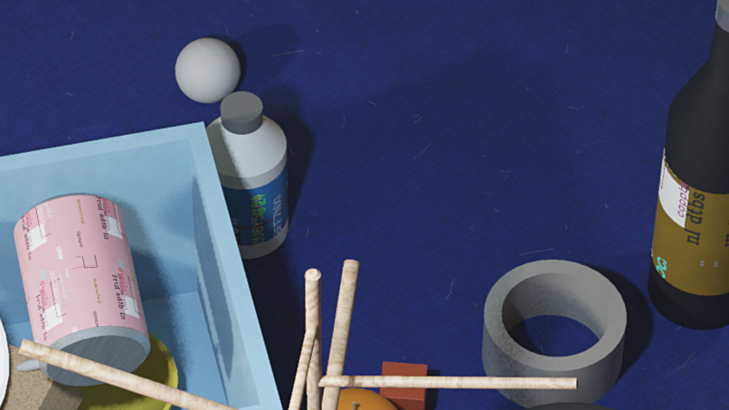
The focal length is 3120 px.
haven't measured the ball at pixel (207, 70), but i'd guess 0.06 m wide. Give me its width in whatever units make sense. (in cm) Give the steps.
Depth ≈ 236.9 cm
Opposite edges: (175, 70), (240, 70)
Size in pixels = 240 − 175 = 65 px
Actual size = depth × size in pixels / focal length = 236.9 × 65 / 3120 = 4.9 cm
